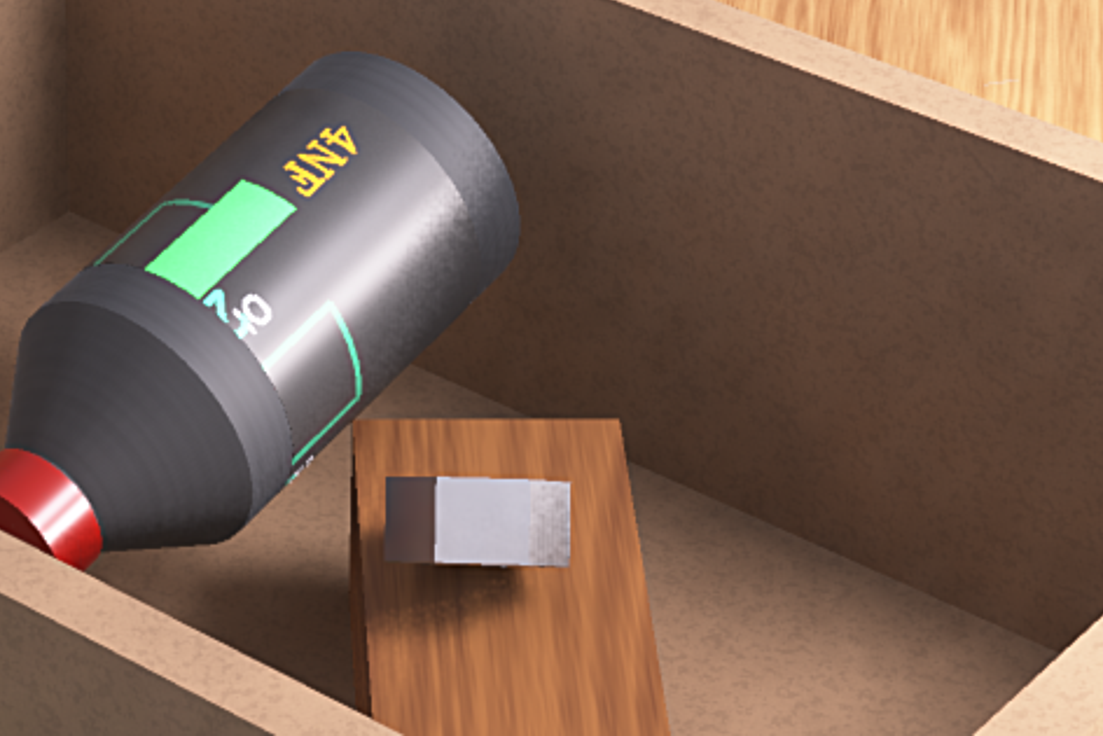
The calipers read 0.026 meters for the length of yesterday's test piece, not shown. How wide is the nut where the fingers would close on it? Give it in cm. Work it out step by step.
Depth ≈ 85.9 cm
Opposite edges: (476, 565), (479, 481)
Apparent size = √((479 − 476)² + (565 − 481)²) = 84 px
Focal length ≈ 4360 px
Real size = depth × apparent size ÷ focal length = 85.9 × 84 ÷ 4360 = 1.7 cm
